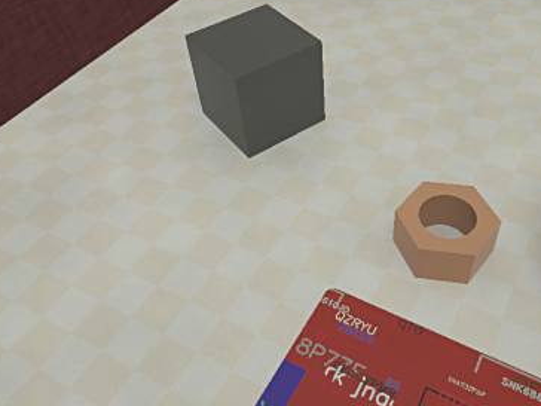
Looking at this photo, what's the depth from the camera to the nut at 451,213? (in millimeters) 207 mm or so.
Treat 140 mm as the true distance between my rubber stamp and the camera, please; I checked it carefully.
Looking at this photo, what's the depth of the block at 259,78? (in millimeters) About 225 mm.
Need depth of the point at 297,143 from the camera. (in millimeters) Around 253 mm.
